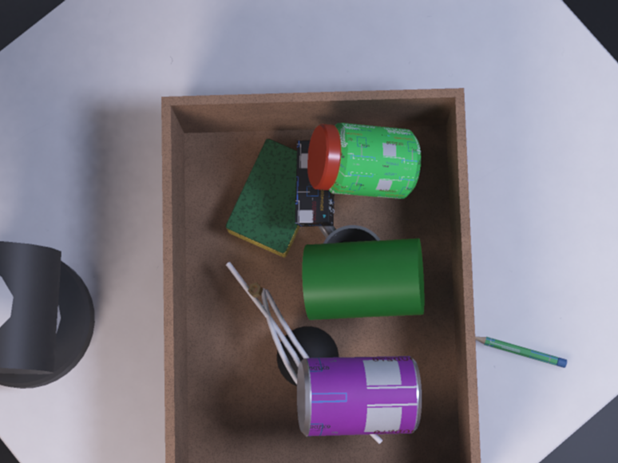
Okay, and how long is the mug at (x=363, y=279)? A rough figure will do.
0.1 m
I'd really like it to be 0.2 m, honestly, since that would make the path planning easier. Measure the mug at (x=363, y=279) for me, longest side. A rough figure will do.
0.1 m
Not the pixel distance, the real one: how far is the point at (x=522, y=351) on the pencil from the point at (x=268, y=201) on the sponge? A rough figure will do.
0.3 m
